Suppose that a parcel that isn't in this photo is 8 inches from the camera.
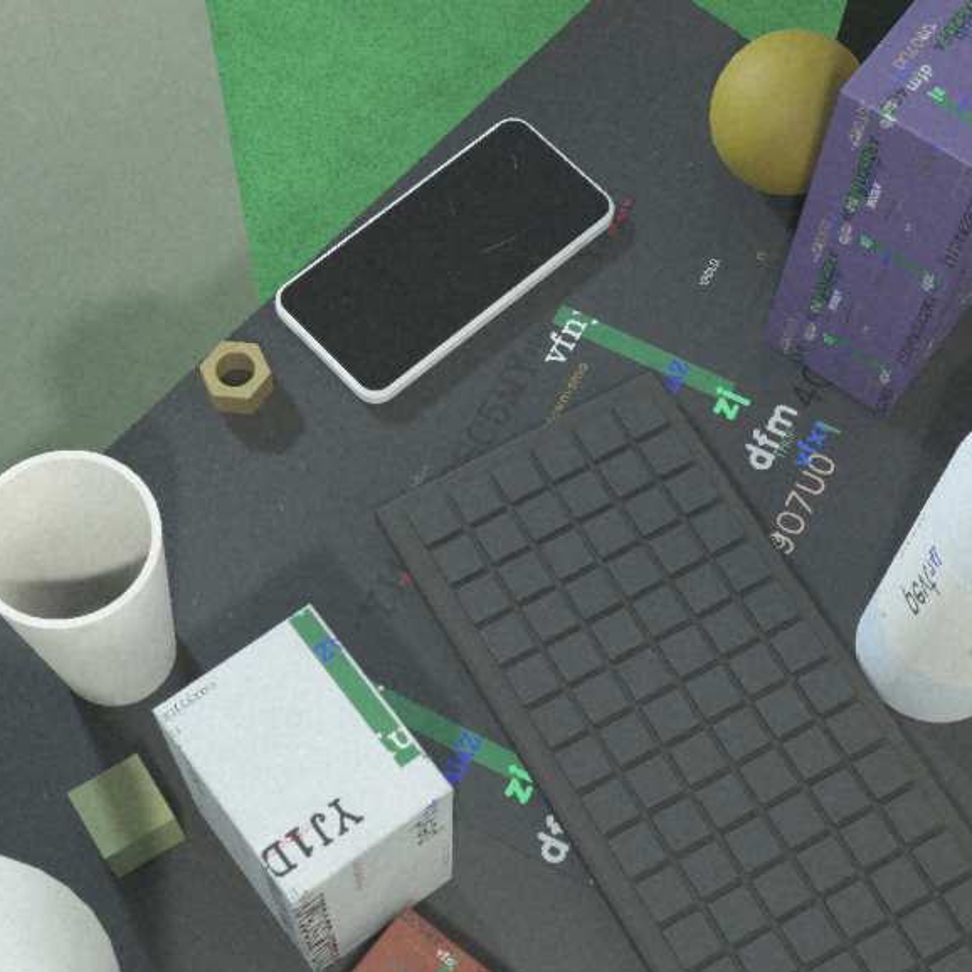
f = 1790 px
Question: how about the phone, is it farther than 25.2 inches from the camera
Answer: Yes.

